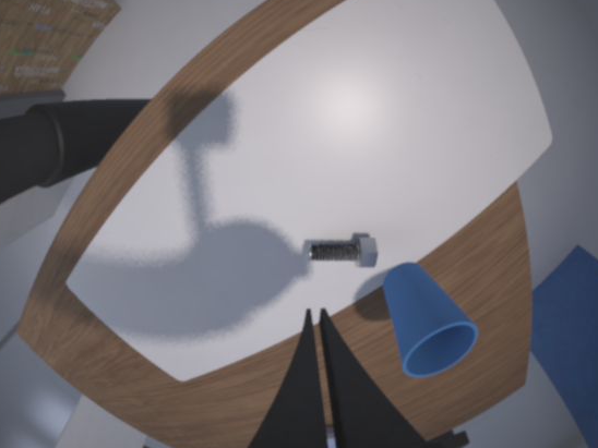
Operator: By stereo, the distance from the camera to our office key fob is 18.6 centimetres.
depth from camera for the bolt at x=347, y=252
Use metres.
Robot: That's 0.215 m.
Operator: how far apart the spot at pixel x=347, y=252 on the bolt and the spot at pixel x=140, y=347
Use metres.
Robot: 0.315 m or so.
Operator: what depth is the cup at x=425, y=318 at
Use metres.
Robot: Depth: 0.169 m.
